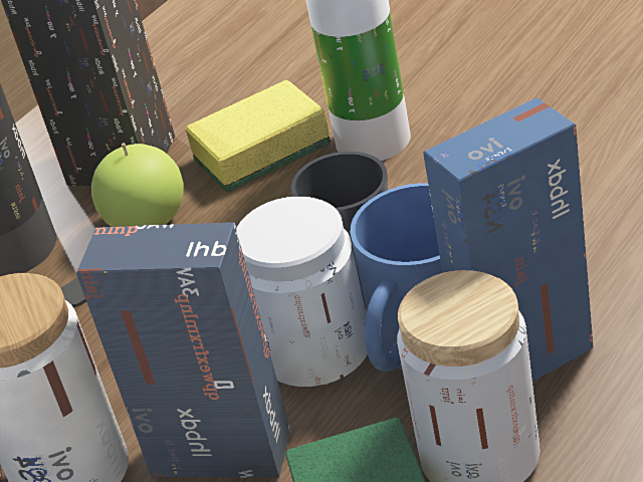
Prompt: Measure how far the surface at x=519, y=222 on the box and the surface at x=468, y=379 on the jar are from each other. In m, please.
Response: 0.108 m.

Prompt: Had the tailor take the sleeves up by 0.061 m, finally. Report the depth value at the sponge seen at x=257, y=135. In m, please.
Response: 1.12 m.

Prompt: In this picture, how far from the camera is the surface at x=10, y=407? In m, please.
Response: 0.823 m.

